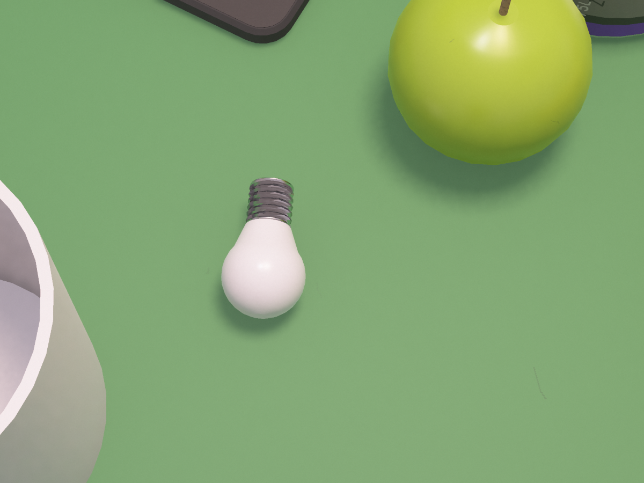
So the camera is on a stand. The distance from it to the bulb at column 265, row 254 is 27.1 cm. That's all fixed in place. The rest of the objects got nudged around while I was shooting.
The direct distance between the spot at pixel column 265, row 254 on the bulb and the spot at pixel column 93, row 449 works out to 5.4 cm.
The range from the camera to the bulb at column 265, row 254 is 27.1 cm.
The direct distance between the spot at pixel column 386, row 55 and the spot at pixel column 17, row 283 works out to 10.3 cm.
